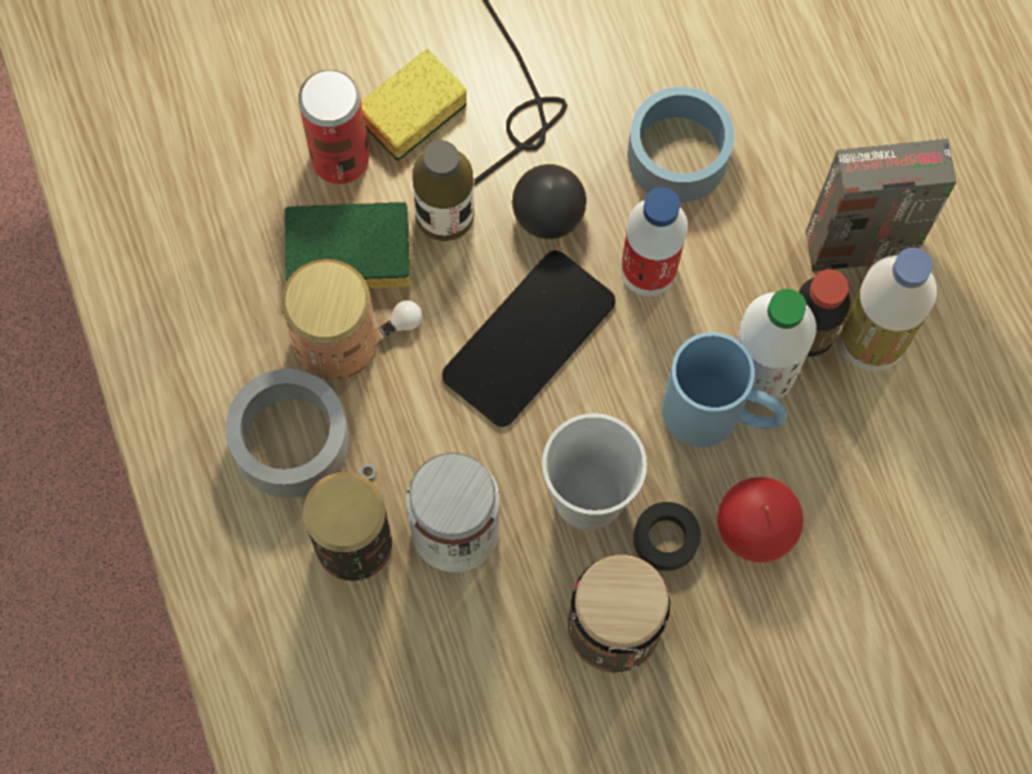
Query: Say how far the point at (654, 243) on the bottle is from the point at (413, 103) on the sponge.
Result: Around 0.28 meters.
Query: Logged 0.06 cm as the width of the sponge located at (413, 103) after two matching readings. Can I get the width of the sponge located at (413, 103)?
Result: I think there's been a mix-up: it looks like 0.06 meters, not 0.06 cm.
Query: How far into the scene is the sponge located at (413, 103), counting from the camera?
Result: Estimated at 1.84 meters.
